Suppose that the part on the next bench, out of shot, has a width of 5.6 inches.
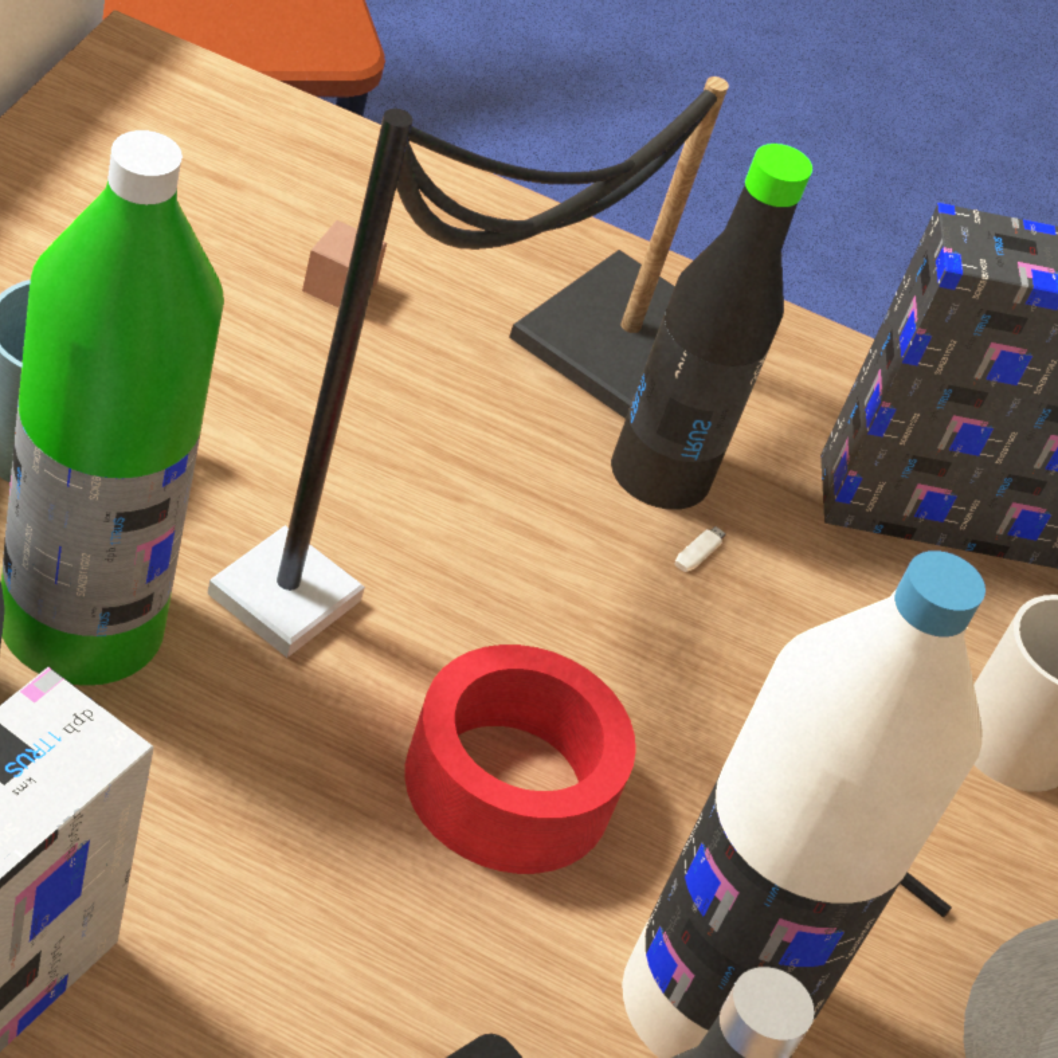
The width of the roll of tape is 4.1 inches.
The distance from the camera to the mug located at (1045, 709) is 46.5 inches.
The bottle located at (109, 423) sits 41 inches from the camera.
